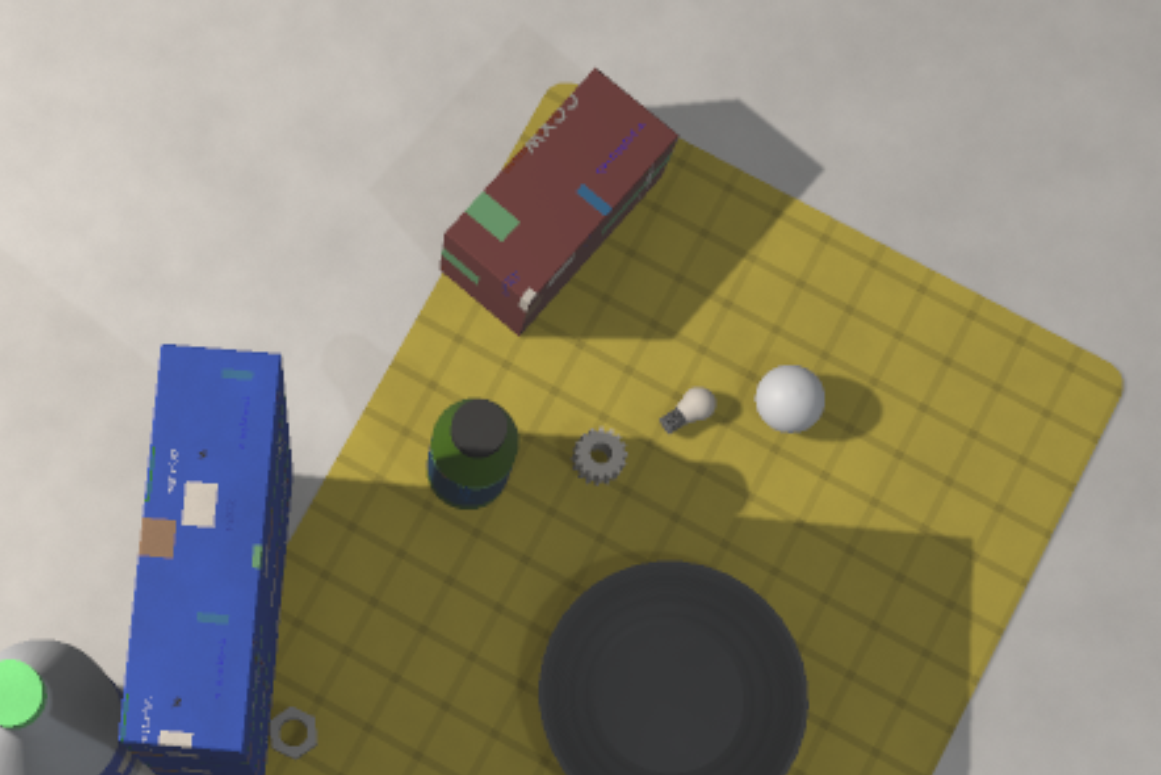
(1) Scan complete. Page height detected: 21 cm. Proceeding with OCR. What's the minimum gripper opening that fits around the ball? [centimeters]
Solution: Approx. 3.7 cm.
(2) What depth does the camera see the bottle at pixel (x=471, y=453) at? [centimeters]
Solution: Approx. 129.6 cm.
